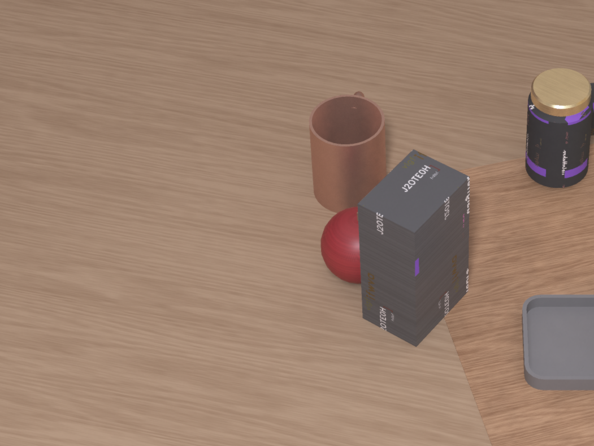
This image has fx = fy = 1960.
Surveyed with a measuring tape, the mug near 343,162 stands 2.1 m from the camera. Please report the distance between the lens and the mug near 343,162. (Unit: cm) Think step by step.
Depth = 210.0 cm (from the question)
No estimate is needed, so the answer is 210.0 cm.
